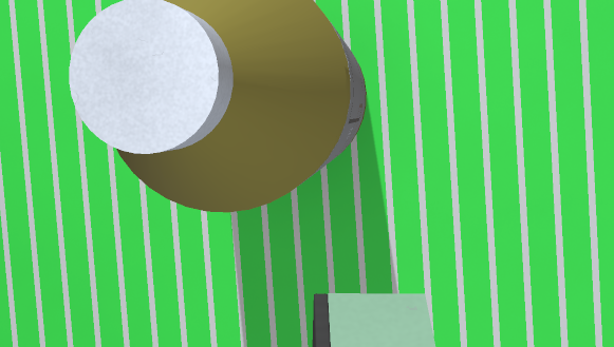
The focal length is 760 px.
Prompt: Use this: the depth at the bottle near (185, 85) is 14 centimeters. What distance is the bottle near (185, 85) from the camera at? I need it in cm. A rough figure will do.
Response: You said it's 14 centimeters.

